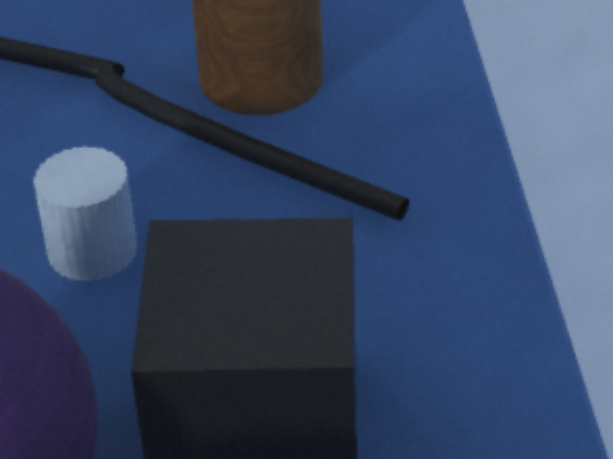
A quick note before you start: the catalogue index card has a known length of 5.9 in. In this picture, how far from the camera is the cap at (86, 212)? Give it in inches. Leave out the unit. 15.6
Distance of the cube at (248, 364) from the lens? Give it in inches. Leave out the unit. 13
